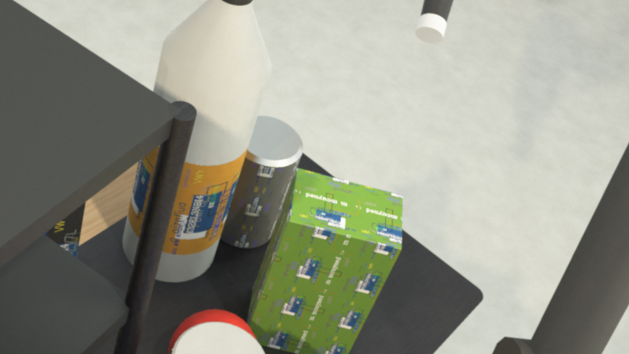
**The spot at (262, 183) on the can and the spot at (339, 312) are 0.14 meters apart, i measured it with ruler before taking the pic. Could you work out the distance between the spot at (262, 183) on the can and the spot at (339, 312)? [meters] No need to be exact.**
That's given as 0.14 meters.

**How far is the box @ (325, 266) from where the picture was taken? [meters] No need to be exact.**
It's 0.8 meters away.

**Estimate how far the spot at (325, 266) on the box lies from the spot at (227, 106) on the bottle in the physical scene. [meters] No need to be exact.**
Straight line: 0.16 meters.

